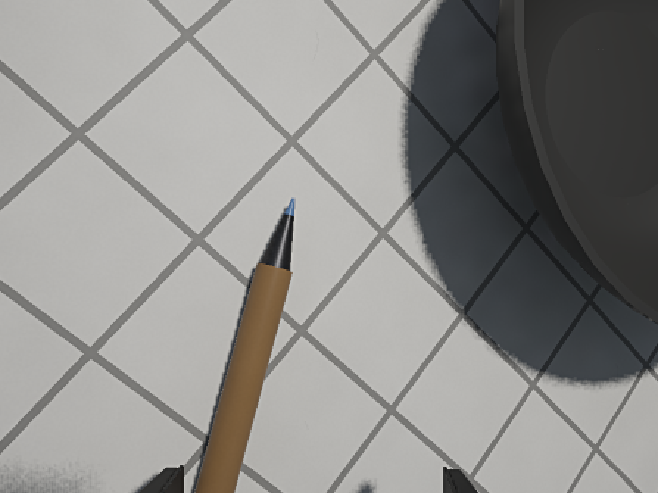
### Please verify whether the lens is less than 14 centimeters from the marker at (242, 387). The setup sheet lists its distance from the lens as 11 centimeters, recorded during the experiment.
Yes.

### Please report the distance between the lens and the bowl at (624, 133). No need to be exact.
16 centimeters.

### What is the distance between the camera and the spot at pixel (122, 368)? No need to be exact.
Depth: 11 centimeters.

